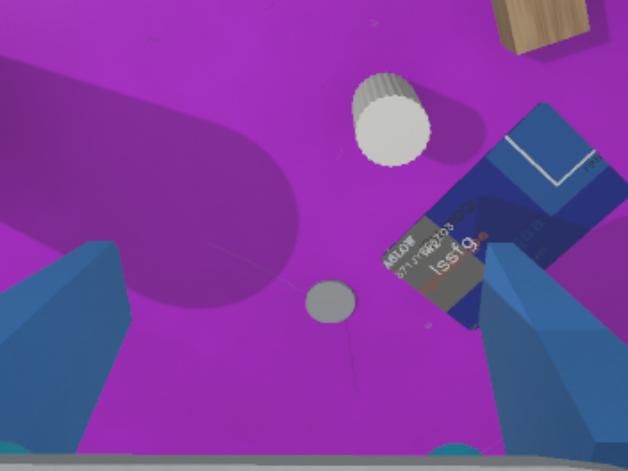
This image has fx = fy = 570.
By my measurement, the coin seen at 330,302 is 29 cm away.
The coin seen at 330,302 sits 29 cm from the camera.
